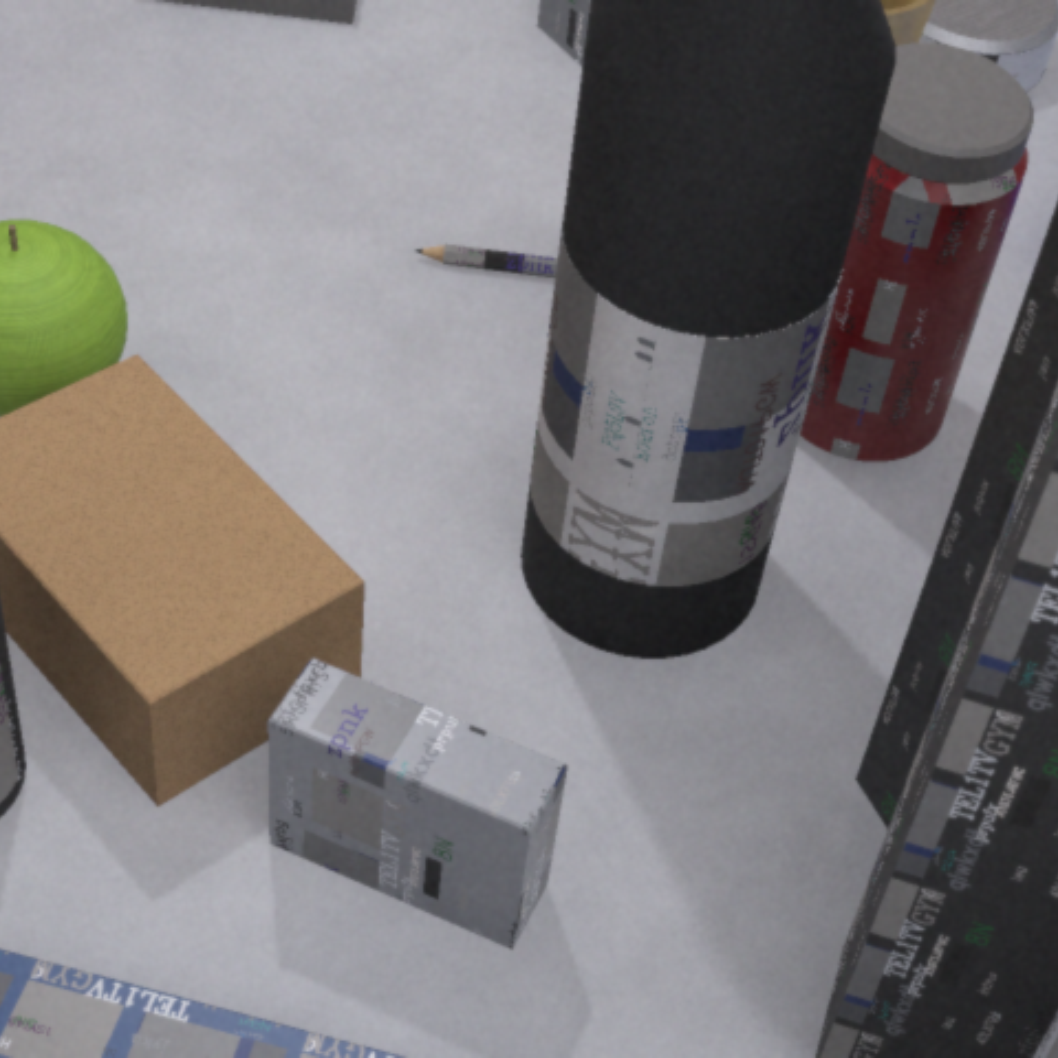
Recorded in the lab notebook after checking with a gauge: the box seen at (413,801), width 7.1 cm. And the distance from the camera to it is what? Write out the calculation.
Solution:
True size ≈ 7.1 cm (from the question)
Opposite edges: (270, 739), (549, 861)
Size in pixels = √((549 - 270)² + (861 - 739)²) = 305 px
Focal length ≈ 2110 px
Distance from the camera = focal length × true size / size in pixels = 2110 × 7.1 / 305 = 49.1 cm
